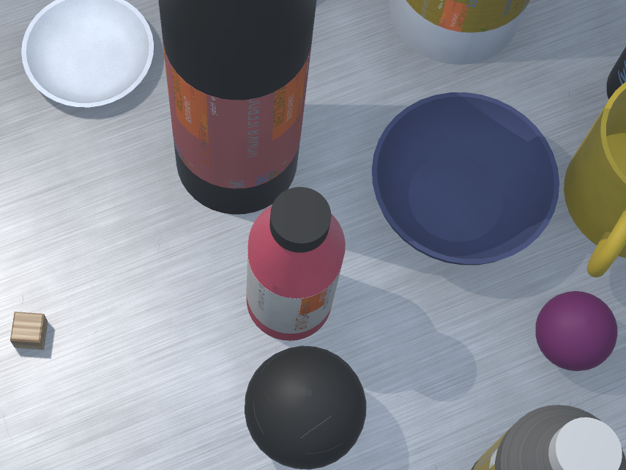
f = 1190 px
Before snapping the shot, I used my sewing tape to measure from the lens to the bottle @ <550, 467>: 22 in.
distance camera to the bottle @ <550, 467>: 22 in
